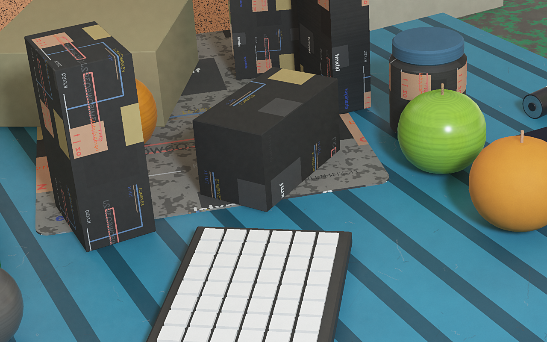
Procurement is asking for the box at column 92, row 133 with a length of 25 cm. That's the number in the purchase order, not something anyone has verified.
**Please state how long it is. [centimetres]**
Roughly 18.5 cm

